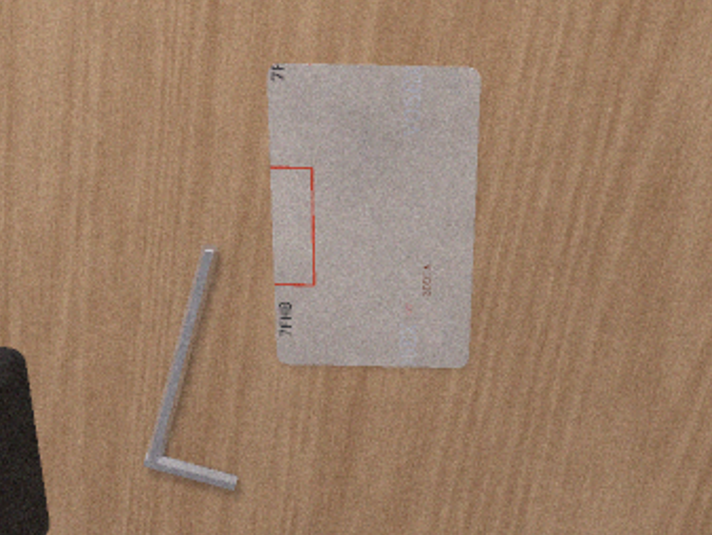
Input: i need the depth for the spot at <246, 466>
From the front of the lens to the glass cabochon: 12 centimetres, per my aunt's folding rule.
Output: 29.5 centimetres
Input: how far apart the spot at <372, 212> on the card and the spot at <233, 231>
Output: 3.8 centimetres
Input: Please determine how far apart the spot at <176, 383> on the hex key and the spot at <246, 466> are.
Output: 3.5 centimetres
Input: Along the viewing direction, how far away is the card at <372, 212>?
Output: 25.8 centimetres
